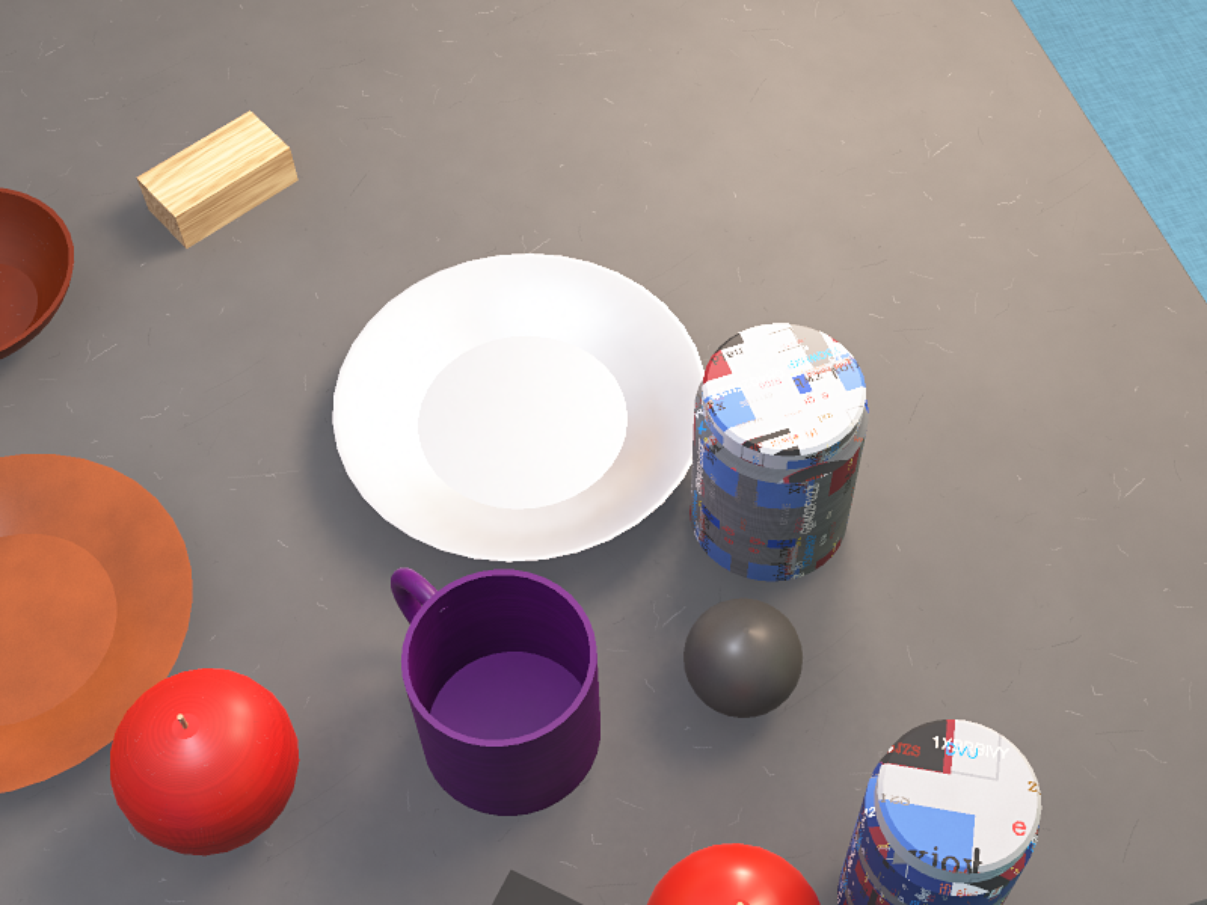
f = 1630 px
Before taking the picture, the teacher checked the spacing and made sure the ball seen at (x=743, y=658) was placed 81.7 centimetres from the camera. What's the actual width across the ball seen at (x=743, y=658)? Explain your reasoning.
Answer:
Distance = 81.7 cm, as given
Endpoints: (684, 658), (801, 658)
Apparent size = 801 - 684 = 117 px
Actual size = distance * apparent size / focal length = 81.7 * 117 / 1630 = 5.9 cm
